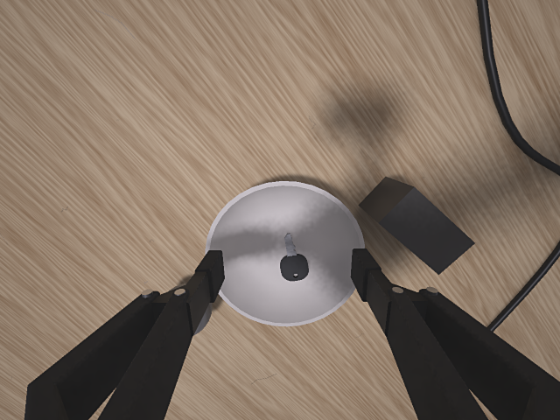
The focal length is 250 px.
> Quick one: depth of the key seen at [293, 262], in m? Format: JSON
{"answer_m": 0.192}
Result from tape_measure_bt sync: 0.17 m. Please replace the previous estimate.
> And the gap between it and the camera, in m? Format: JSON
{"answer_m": 0.17}
